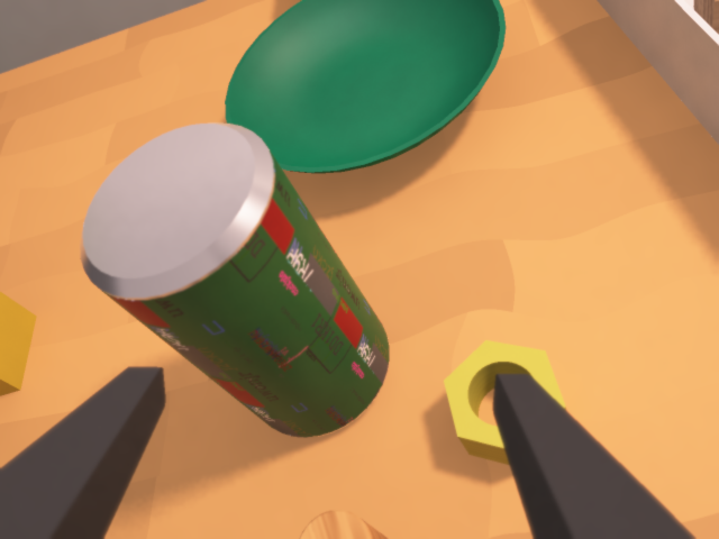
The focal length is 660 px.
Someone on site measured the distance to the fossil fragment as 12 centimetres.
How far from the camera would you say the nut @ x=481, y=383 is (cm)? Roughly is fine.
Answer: 25 centimetres
